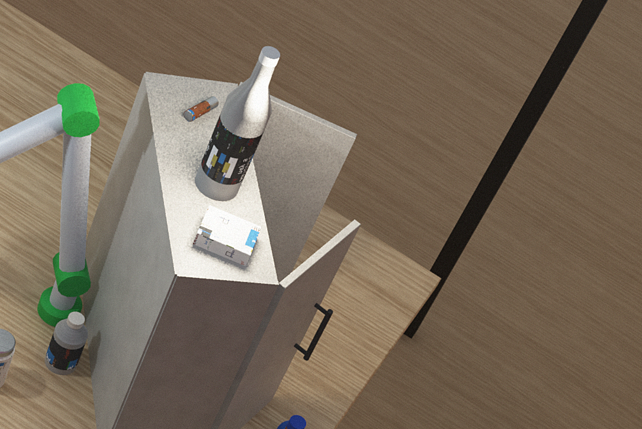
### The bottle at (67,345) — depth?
Approx. 3.04 m

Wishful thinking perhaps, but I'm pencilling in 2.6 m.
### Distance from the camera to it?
Approx. 3.04 m

